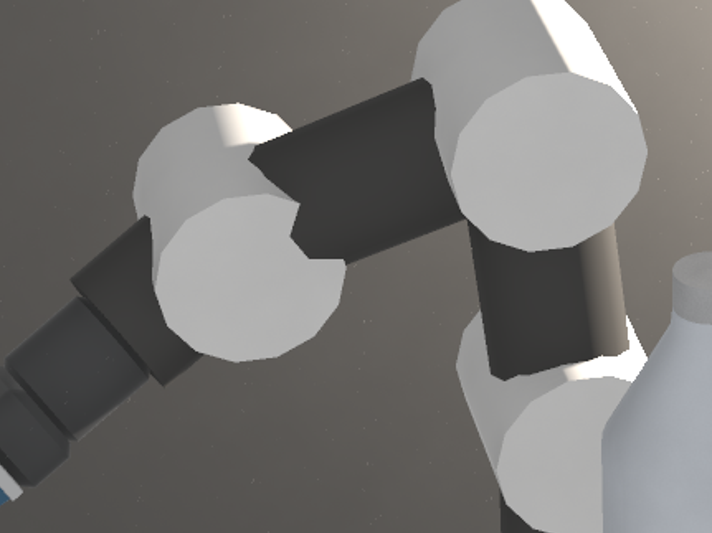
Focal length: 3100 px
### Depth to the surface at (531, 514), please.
1.36 m.

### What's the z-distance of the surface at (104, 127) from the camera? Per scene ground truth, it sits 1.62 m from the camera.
1.62 m.

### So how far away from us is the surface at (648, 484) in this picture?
1.22 m.

